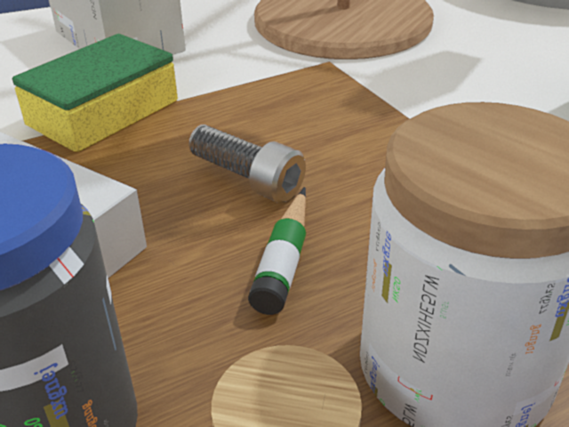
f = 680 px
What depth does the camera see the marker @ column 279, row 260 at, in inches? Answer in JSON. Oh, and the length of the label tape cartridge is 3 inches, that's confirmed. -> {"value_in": 12.4}
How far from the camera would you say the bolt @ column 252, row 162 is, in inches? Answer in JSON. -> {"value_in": 14.8}
